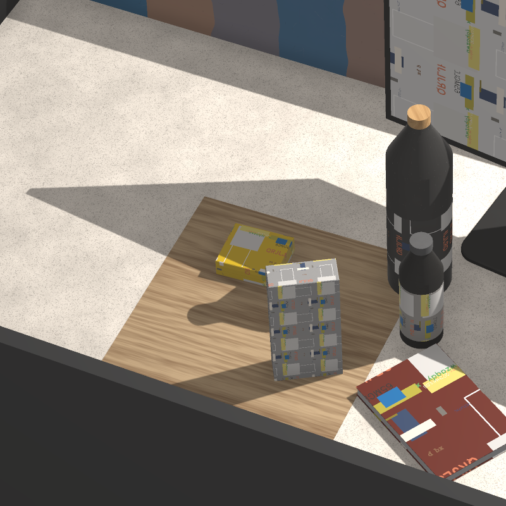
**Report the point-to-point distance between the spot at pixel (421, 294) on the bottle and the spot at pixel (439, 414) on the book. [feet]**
The segment joining the spot at pixel (421, 294) on the bottle and the spot at pixel (439, 414) on the book has a length of 0.5 ft.

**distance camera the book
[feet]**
The scene depth at the book is 11.4 ft.

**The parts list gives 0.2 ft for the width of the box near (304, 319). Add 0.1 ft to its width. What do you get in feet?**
It works out to 0.3 ft.

